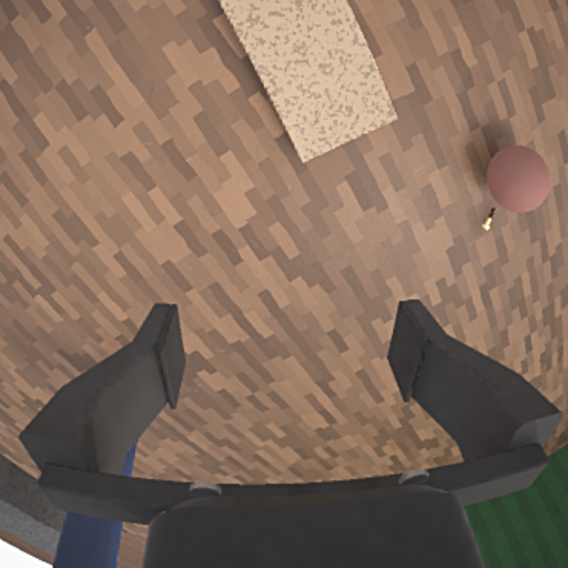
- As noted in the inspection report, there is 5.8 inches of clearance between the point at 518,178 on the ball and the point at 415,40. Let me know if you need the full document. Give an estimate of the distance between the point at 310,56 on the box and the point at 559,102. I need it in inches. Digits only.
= 10.9
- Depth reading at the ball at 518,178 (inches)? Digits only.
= 11.1
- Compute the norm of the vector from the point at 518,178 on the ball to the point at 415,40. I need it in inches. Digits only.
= 5.8
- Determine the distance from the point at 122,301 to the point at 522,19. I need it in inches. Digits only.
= 19.3
